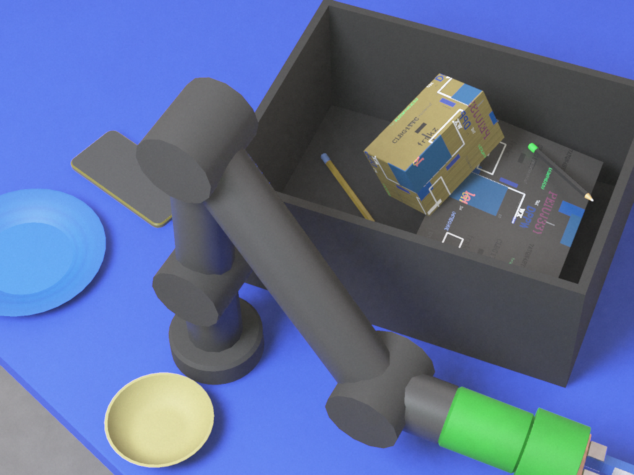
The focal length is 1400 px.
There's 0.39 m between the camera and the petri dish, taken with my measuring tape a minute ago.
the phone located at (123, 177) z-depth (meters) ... 1.68
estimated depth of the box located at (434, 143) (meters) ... 1.48
